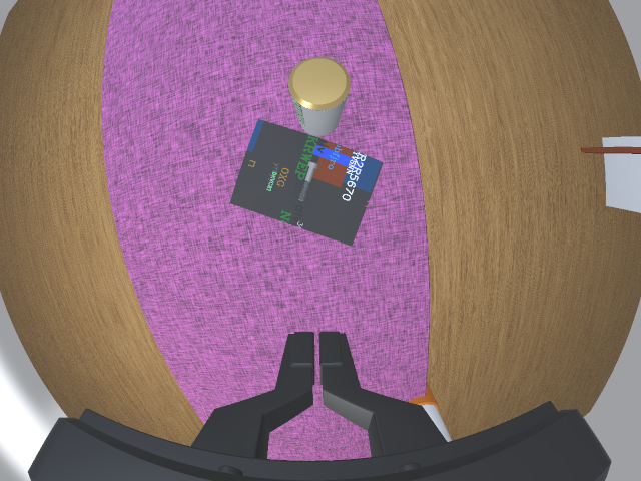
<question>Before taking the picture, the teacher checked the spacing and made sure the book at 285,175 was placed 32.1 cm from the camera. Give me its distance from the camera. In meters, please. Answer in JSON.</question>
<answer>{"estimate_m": 0.321}</answer>
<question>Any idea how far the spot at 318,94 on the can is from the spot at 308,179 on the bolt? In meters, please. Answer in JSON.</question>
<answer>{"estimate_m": 0.134}</answer>
